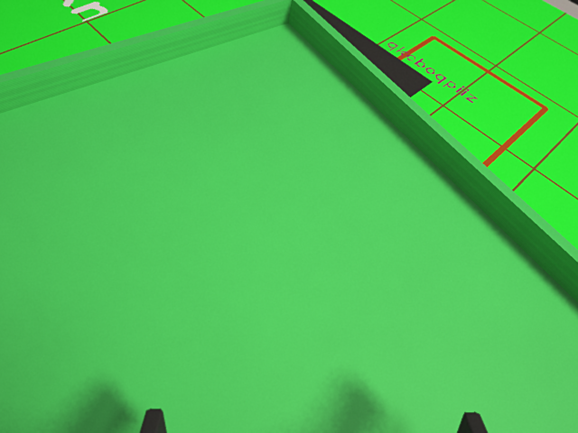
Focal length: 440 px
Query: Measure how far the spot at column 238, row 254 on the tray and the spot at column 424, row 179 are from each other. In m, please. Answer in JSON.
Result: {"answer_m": 0.089}
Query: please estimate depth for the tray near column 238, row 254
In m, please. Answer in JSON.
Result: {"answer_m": 0.163}
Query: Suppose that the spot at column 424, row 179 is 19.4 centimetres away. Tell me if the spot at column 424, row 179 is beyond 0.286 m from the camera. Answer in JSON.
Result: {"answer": false}
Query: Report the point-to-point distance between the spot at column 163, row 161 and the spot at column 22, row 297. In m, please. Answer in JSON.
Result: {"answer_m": 0.072}
